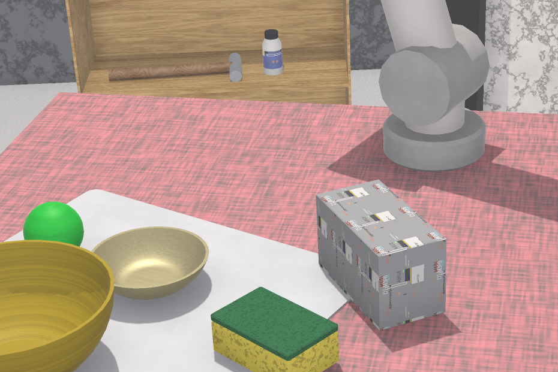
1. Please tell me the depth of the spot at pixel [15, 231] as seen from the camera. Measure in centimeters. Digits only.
125.5
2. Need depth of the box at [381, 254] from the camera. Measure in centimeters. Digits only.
102.7
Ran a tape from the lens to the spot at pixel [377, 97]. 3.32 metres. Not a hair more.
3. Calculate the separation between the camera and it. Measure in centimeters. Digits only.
332
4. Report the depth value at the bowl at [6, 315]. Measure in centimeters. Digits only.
105
